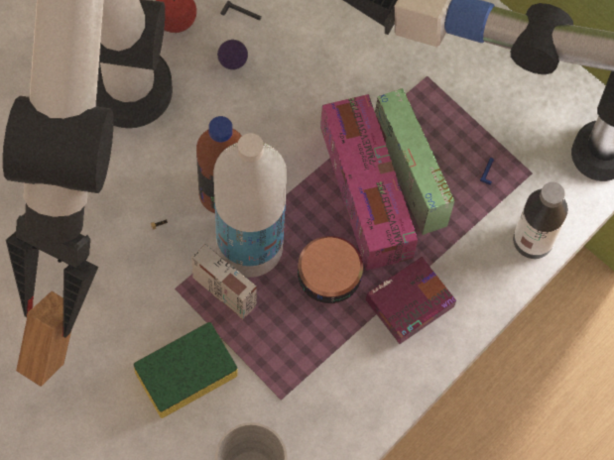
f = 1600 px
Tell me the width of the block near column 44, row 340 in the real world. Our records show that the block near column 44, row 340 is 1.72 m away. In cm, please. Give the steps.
Depth ≈ 172.0 cm, as given
Edges: (24, 333), (68, 343)
Size in pixels = √((68 - 24)² + (343 - 333)²) = 45 px
Physical size = depth × size in pixels / focal length = 172.0 × 45 / 1600 = 4.8 cm
